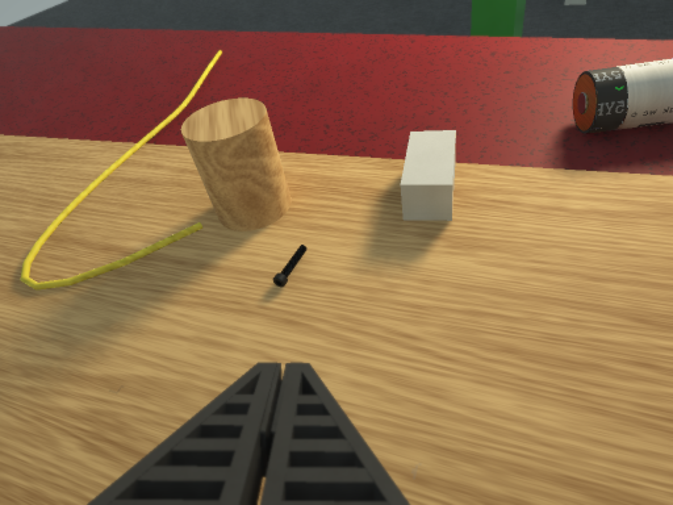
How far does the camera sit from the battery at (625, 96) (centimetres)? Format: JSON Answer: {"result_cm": 23.7}
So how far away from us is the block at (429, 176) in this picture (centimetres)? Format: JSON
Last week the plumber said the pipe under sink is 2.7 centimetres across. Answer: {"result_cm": 21.6}
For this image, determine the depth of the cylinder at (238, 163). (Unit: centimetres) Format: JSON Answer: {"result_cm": 21.5}
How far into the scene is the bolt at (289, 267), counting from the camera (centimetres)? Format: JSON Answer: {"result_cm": 21.1}
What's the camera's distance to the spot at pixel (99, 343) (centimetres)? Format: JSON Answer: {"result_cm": 20.2}
